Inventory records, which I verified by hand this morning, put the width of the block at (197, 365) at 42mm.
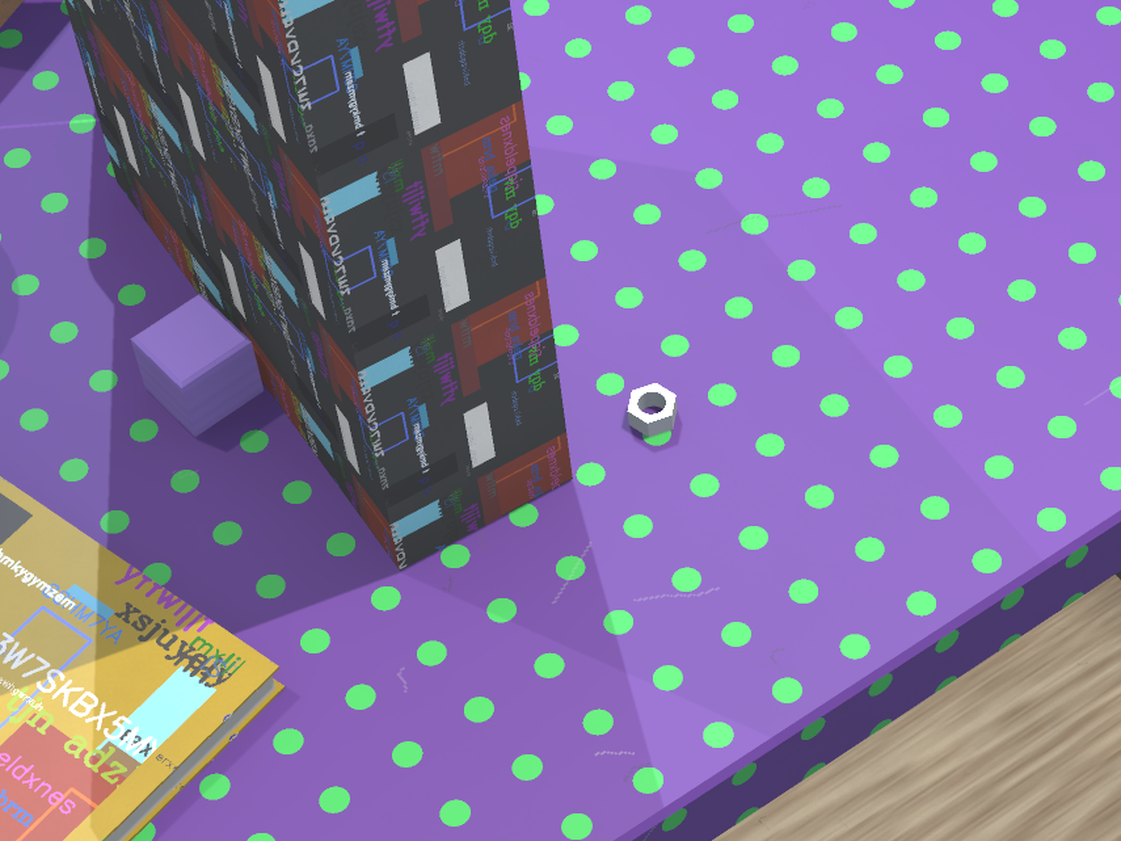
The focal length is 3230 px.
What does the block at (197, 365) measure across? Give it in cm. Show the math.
Actual size ≈ 4.2 cm (as stated)
So the width is 4.2 cm.
